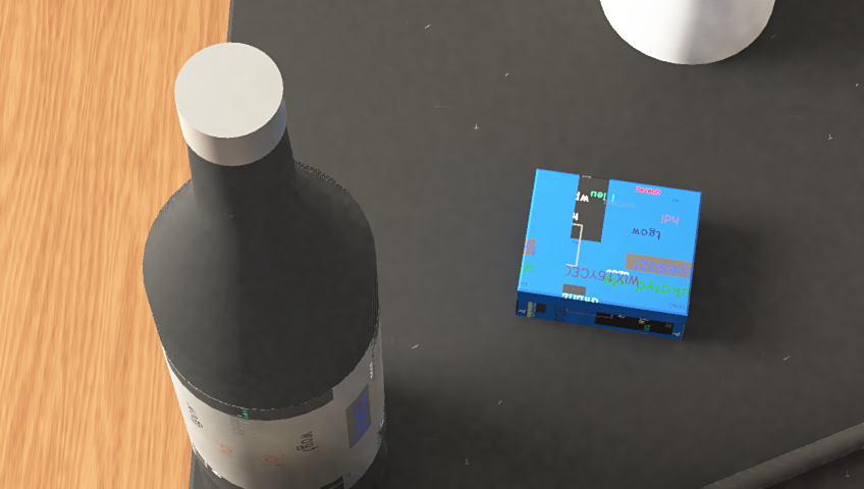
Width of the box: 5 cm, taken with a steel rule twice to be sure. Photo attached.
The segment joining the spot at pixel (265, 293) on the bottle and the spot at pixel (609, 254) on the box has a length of 18 cm.
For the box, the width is 5 cm.
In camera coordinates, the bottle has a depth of 48 cm.
